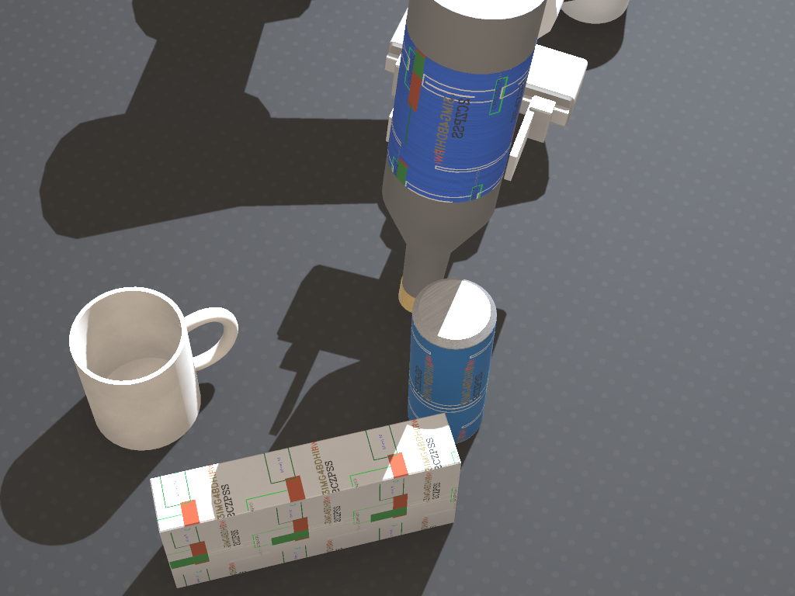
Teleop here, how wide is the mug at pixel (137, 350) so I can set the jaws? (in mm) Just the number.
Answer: 100
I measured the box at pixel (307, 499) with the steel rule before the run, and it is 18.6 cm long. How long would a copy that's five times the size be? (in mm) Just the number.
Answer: 930
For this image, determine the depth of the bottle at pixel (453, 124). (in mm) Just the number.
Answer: 779
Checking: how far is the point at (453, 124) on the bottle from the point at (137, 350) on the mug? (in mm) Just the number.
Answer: 311
